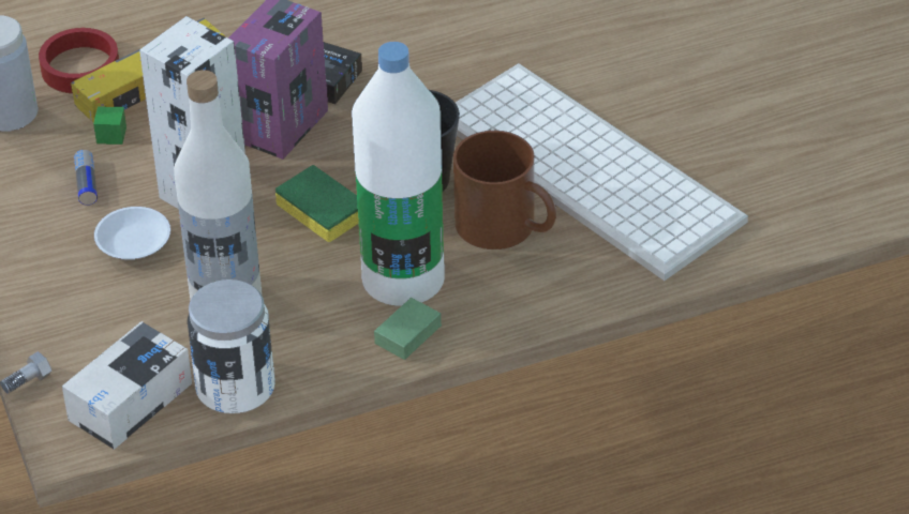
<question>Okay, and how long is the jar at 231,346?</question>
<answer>The longest visible dimension of the jar at 231,346 is 0.14 metres.</answer>
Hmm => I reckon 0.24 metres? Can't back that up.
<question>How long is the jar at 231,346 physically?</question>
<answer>The overall length of the jar at 231,346 works out to 0.14 metres.</answer>
